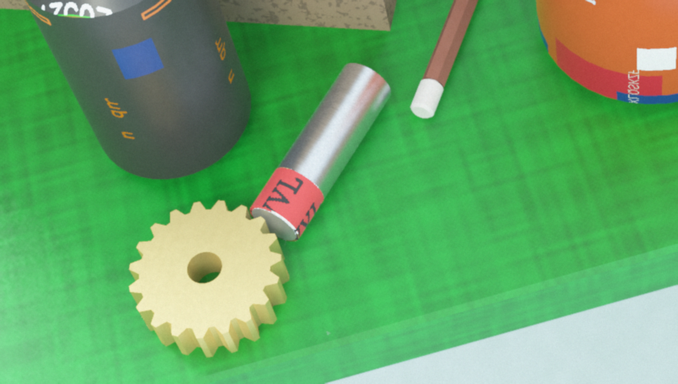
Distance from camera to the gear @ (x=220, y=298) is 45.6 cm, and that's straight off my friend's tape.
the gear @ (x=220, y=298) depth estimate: 45.6 cm.
